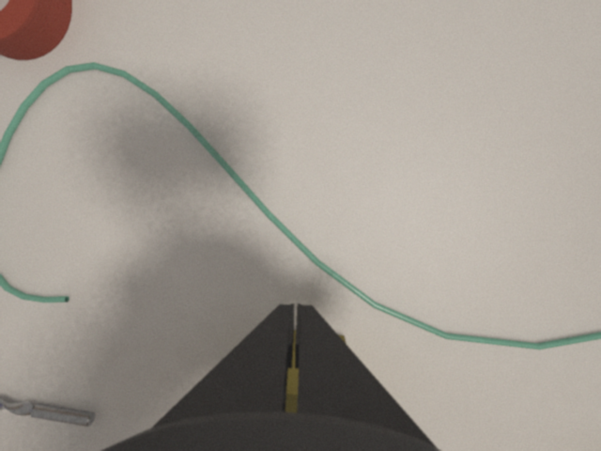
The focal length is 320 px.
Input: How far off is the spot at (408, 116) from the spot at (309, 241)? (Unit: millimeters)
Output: 75mm.
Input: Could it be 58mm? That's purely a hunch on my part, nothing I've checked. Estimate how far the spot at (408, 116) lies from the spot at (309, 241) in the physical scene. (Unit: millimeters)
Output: 75mm.
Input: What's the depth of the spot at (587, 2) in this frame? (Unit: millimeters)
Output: 141mm.
